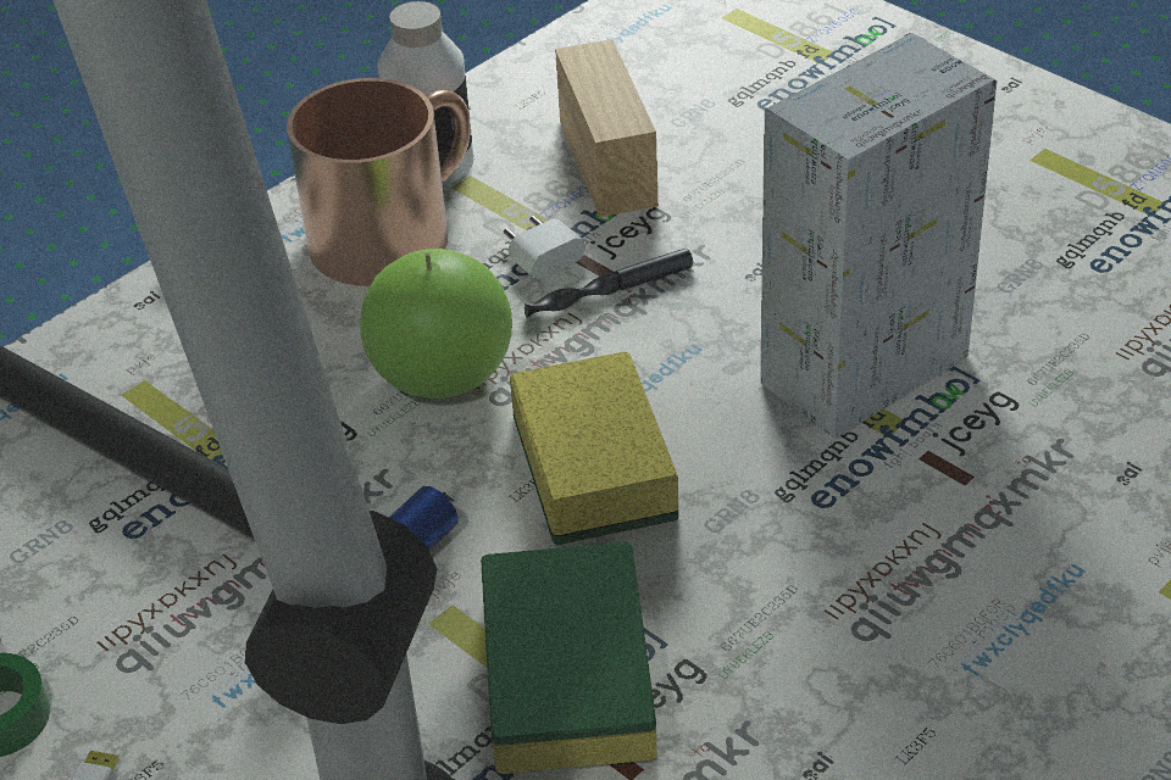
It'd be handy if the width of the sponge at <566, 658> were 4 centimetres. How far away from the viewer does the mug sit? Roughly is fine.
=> 116 centimetres
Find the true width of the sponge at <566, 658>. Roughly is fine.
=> 7 centimetres
